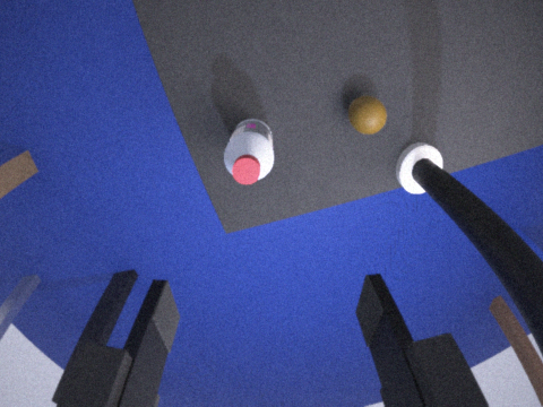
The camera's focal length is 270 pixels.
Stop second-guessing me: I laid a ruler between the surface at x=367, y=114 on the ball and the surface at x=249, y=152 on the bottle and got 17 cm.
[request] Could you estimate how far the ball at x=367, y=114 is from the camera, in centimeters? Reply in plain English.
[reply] The ball at x=367, y=114 sits 32.8 cm from the camera.
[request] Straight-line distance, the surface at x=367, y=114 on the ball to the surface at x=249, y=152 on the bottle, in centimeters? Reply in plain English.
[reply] Going straight from the surface at x=367, y=114 on the ball to the surface at x=249, y=152 on the bottle covers 17 cm.
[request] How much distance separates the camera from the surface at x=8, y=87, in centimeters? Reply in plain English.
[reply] The camera is separated from the surface at x=8, y=87 by 92.3 cm.
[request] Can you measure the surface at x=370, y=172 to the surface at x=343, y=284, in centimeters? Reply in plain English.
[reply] Measured point to point, the surface at x=370, y=172 and the surface at x=343, y=284 are 139.3 cm apart.
